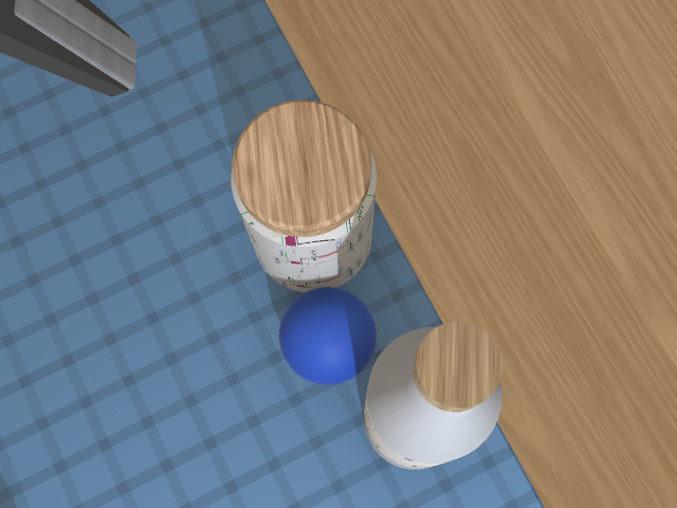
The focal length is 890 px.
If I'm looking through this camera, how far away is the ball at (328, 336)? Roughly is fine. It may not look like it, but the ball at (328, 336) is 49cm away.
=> Based on your figure, 49cm.
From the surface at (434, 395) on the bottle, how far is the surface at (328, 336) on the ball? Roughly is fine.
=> Straight line: 19cm.
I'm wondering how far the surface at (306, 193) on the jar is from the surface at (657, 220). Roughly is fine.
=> I get 119cm.
